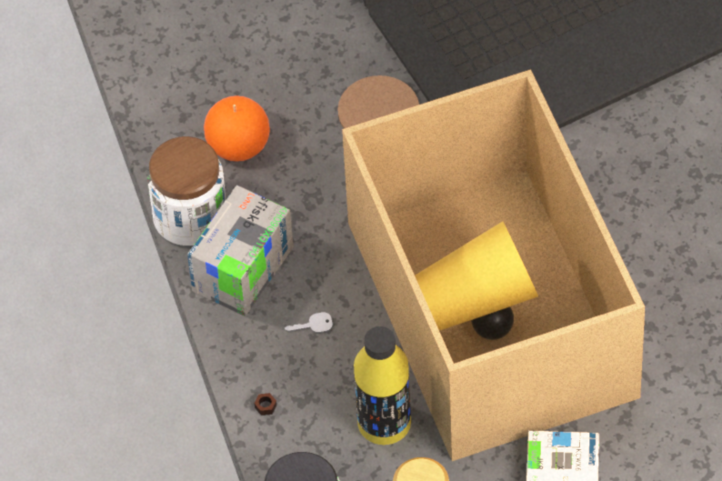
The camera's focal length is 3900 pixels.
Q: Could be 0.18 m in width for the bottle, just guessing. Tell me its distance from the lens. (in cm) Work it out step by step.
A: True span ≈ 5.1 cm
Opposite edges: (355, 386), (408, 384)
Apparent span = √((408 − 355)² + (386 − 384)²) = 53 px
Depth = focal length × true span / apparent span = 3900 × 5.1 / 53 = 375.3 cm
